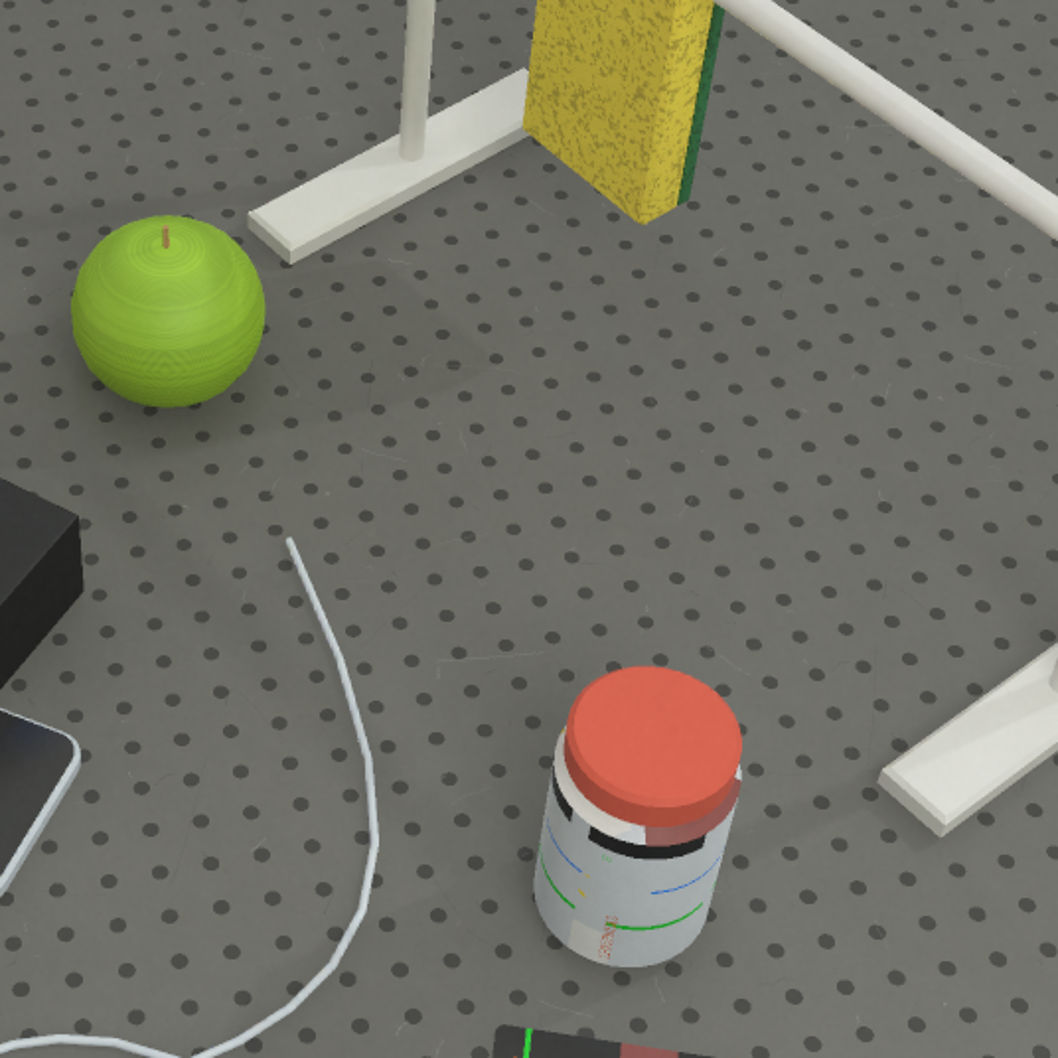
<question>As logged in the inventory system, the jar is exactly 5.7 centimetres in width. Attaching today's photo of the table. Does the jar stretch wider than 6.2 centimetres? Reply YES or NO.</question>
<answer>NO</answer>
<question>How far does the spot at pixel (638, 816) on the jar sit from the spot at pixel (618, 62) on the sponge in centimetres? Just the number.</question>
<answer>31.4</answer>
